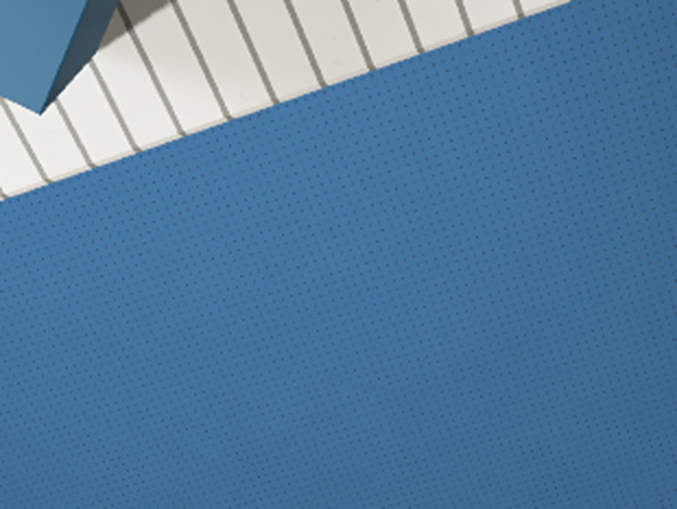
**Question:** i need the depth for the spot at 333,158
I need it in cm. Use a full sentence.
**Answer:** The distance between the lens and the spot at 333,158 is 117.2 cm.

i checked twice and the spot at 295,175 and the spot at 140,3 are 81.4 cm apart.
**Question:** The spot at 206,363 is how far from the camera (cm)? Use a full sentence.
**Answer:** The spot at 206,363 sits 119.8 cm from the camera.

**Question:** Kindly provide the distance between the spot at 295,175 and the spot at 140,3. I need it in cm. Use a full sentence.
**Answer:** The straight-line distance between the spot at 295,175 and the spot at 140,3 is 81.4 cm.

